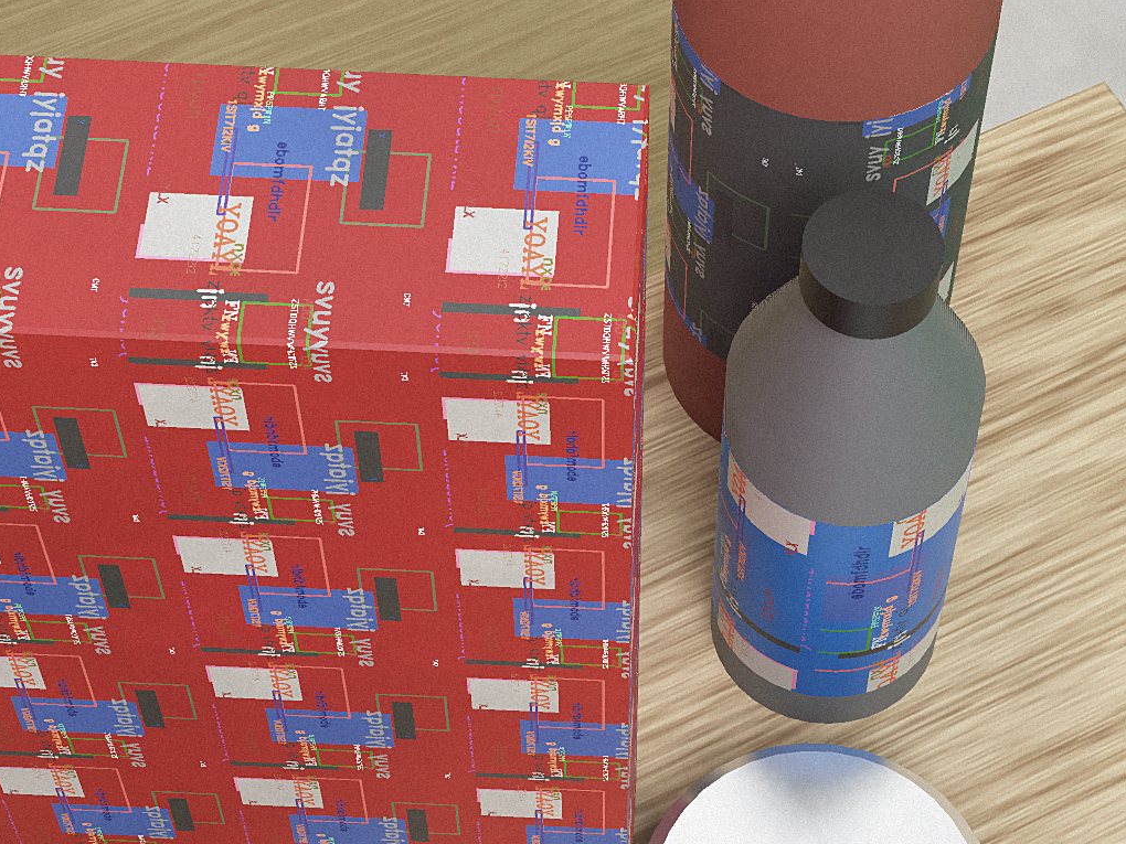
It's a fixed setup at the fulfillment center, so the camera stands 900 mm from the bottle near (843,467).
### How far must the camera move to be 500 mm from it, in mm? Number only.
400

